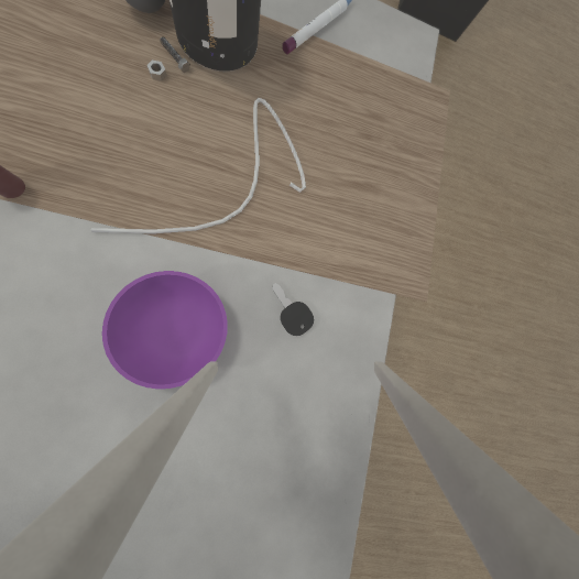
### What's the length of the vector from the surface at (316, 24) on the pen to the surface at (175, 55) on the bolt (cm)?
About 14.5 centimeters.

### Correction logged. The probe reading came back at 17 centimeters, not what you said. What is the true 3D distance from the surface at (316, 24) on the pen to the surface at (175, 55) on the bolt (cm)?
17 centimeters.

